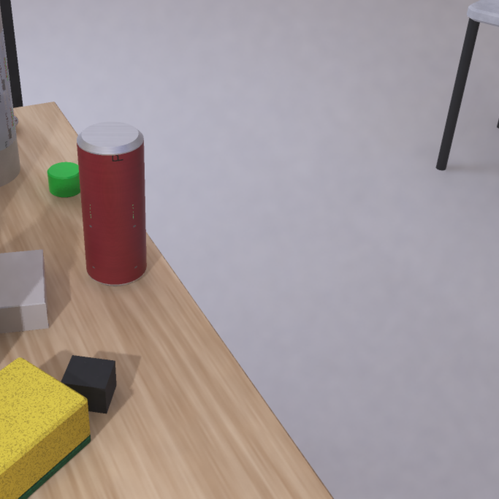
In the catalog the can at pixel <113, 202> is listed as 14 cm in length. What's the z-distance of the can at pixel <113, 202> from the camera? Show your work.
True size ≈ 14.0 cm (given)
Edges: (109, 122), (116, 285)
Size in pixels = √((116 − 109)² + (285 − 122)²) = 163 px
Focal length ≈ 750 px
Distance from the camera = focal length × true size / size in pixels = 750 × 14.0 / 163 = 64.4 cm
